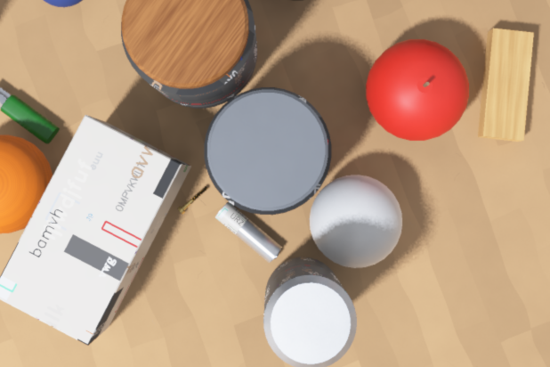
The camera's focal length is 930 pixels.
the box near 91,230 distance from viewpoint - 591 mm
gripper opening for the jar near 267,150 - 78 mm
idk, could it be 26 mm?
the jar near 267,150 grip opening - 78 mm
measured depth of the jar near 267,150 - 572 mm
